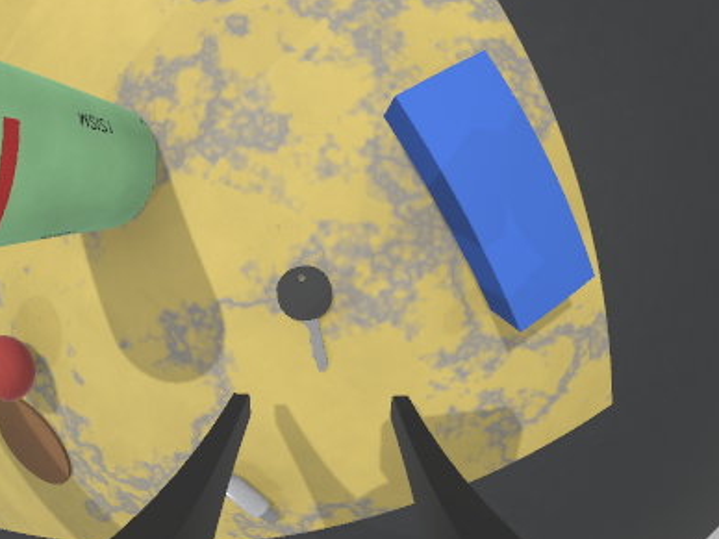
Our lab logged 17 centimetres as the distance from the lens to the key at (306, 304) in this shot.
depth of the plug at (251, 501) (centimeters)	18.1
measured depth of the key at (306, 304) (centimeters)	17
